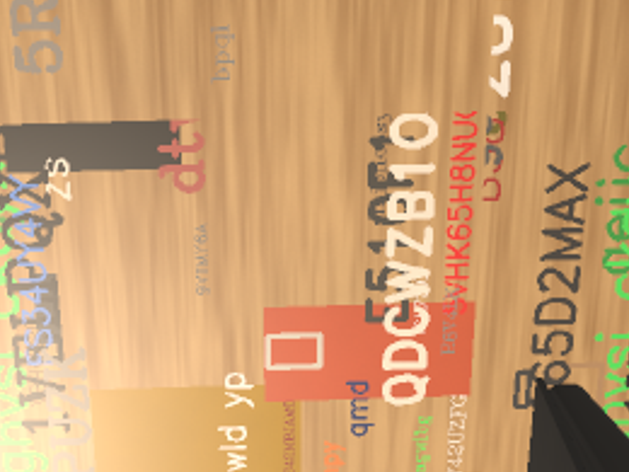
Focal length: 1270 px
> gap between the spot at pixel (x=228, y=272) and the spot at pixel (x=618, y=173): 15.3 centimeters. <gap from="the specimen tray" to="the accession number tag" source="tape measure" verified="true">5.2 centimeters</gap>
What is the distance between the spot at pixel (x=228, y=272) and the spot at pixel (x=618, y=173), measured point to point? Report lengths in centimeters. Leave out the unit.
15.3
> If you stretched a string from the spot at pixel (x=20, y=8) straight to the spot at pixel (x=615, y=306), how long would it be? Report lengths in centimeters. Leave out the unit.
25.6
